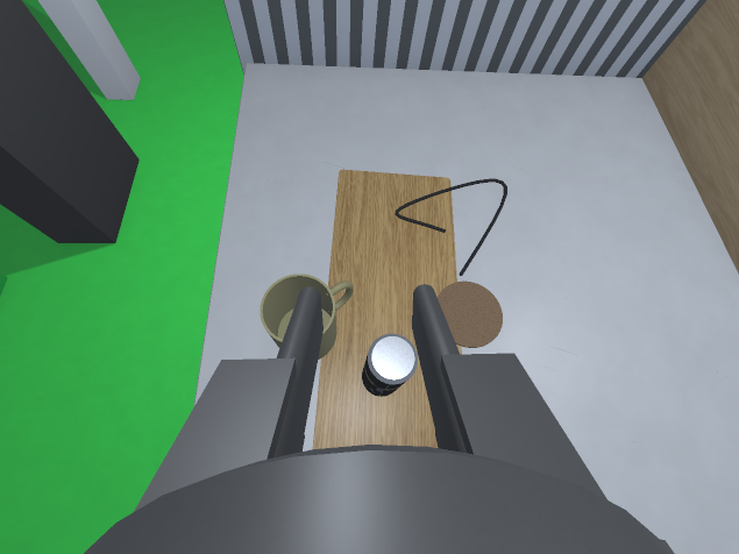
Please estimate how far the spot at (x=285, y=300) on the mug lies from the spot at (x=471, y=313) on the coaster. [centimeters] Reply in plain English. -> Estimated: 27.3 centimetres.
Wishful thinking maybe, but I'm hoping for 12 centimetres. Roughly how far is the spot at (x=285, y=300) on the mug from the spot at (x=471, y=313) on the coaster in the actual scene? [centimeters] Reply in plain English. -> Around 27.3 centimetres.
